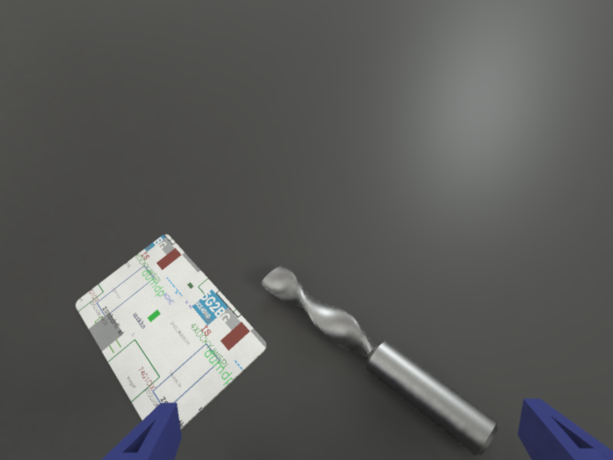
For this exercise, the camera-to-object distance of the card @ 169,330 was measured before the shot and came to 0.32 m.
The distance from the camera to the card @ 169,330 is 0.32 m.
